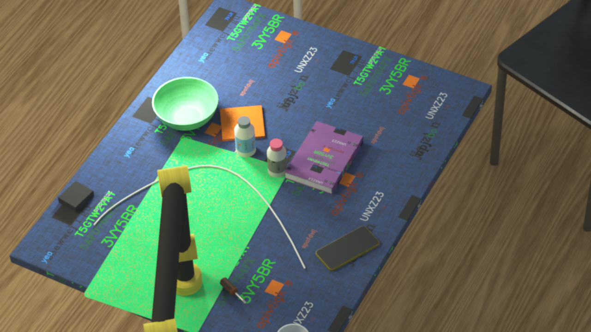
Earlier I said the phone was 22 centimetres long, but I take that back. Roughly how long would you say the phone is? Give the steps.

Depth ≈ 393.9 cm
Endpoints: (322, 262), (373, 234)
Size in pixels = √((373 - 322)² + (262 - 234)²) = 58 px
Focal length ≈ 1700 px
Physical size = depth × size in pixels / focal length = 393.9 × 58 / 1700 = 13.4 cm
